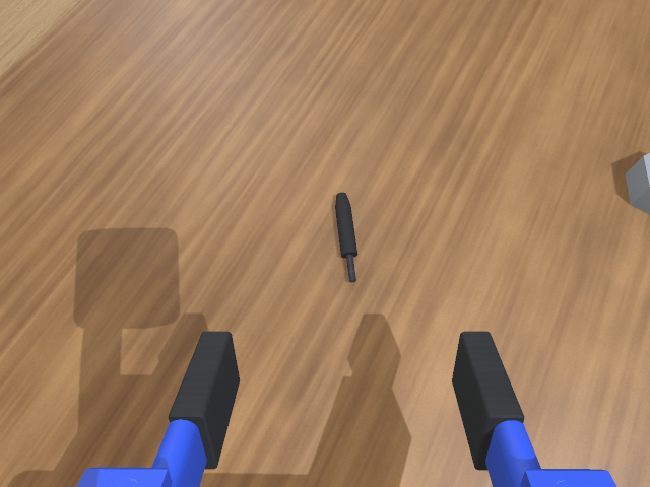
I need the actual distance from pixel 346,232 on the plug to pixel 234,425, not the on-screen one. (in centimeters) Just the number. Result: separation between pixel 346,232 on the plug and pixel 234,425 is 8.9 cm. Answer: 8.9
